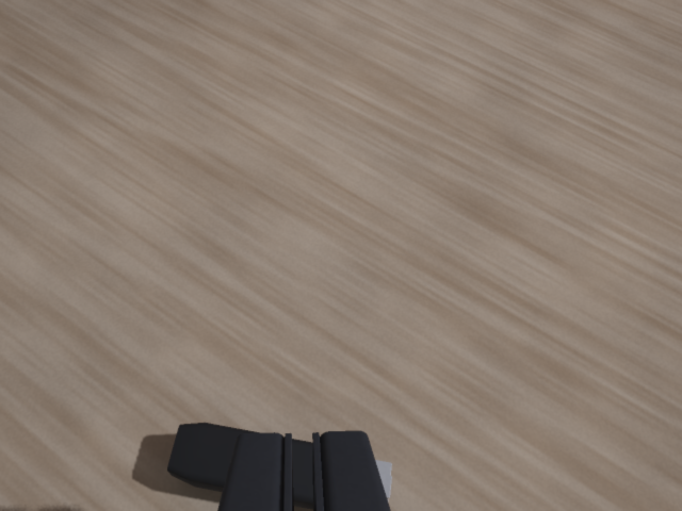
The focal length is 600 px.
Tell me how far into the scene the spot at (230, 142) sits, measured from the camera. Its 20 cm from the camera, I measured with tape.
20 cm.
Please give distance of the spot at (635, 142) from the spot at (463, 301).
9.2 cm.
